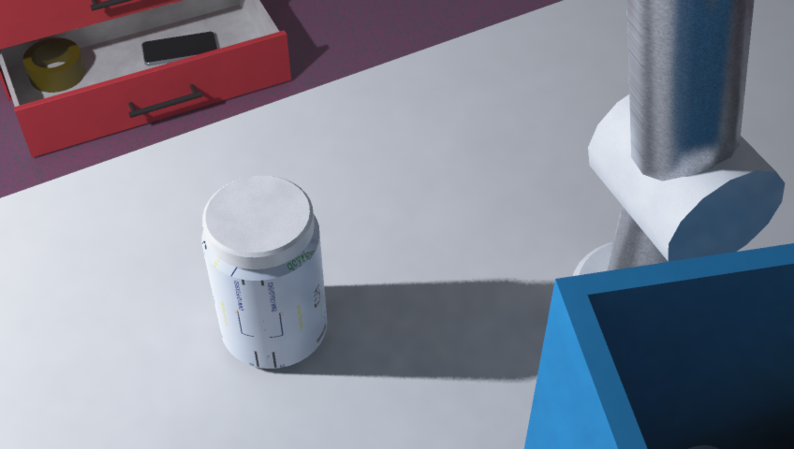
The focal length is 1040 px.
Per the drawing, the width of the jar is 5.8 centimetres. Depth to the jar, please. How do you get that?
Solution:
True size ≈ 5.8 cm (your figure)
Edges: (208, 276), (322, 267)
Size in pixels = √((322 - 208)² + (276 - 267)²) = 114 px
Distance from the camera = focal length · true size / size in pixels = 1040 · 5.8 / 114 = 52.9 cm
